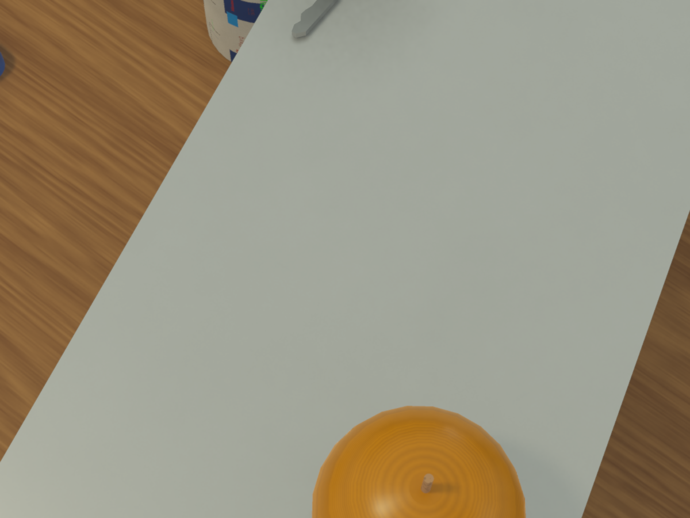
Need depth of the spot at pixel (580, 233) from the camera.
404 millimetres.
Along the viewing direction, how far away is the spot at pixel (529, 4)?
445 millimetres.
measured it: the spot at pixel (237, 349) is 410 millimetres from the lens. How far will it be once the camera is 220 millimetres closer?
190 millimetres.
